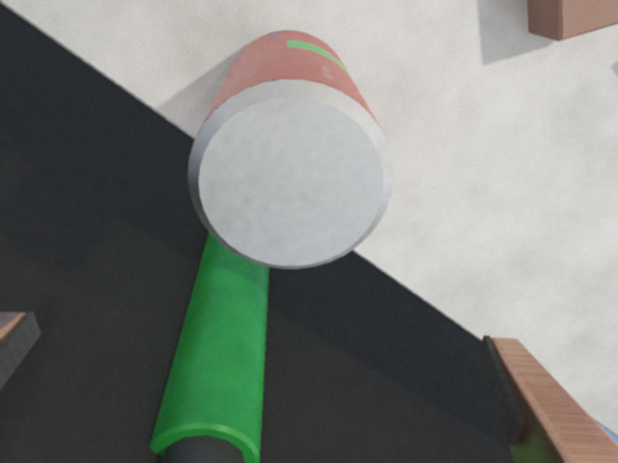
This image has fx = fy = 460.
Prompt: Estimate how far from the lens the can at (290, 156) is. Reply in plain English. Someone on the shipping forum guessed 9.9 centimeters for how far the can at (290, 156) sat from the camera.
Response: The can at (290, 156) sits 14.1 centimeters from the camera.

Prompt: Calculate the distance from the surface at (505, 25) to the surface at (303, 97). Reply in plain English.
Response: Measured in 3D, the distance from the surface at (505, 25) to the surface at (303, 97) is 16.3 centimeters.

